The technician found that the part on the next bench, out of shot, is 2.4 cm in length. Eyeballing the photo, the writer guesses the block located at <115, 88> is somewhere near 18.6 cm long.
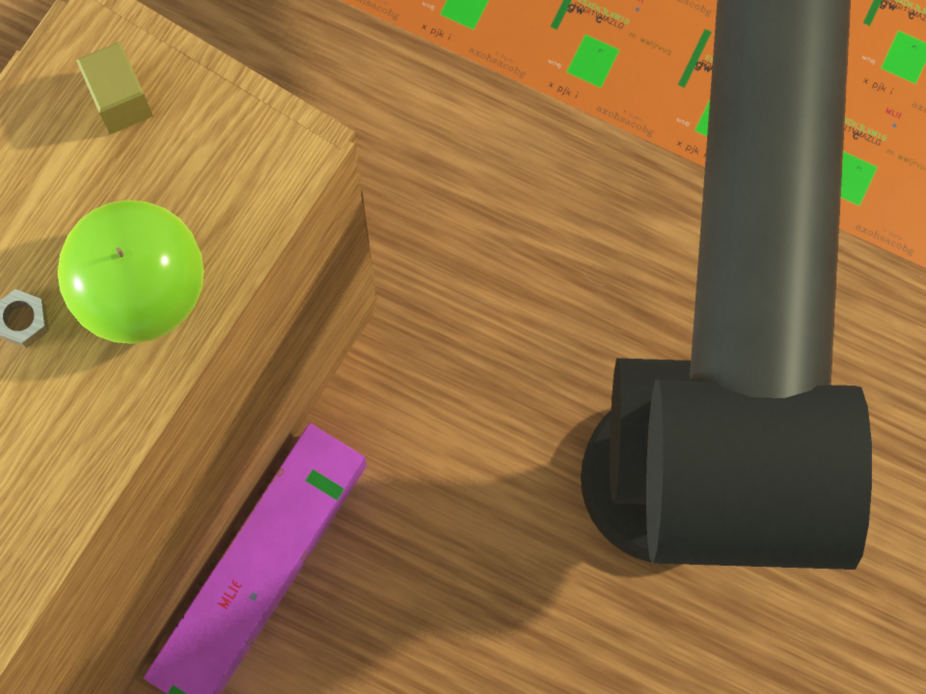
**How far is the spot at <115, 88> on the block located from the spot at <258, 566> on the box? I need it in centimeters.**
Around 44.1 cm.

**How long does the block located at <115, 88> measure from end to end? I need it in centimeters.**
Around 4.5 cm.

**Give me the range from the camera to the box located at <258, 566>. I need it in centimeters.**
Around 148.3 cm.

